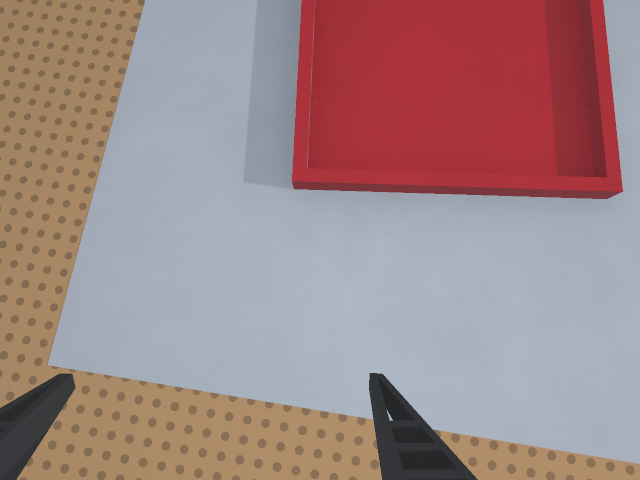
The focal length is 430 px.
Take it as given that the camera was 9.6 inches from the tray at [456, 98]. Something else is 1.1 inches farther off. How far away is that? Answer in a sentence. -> It works out to 10.7 inches.
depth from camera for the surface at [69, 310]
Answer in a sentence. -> The camera is 8.9 inches from the surface at [69, 310].
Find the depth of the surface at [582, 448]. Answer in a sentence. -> The camera is 8.3 inches from the surface at [582, 448].
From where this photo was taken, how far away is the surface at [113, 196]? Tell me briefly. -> 9.4 inches.
